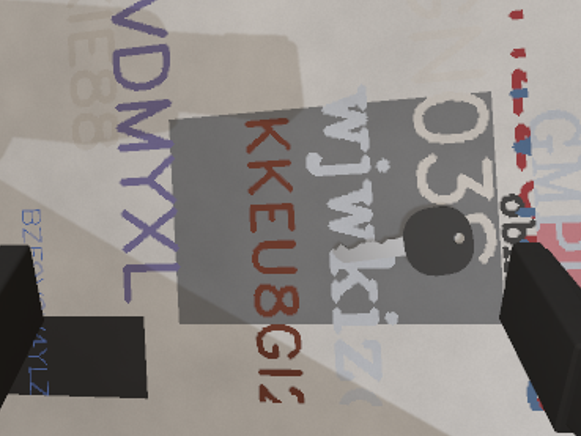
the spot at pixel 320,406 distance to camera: 264 mm
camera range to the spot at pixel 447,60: 245 mm
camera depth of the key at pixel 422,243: 248 mm
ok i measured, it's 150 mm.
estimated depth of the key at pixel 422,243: 150 mm
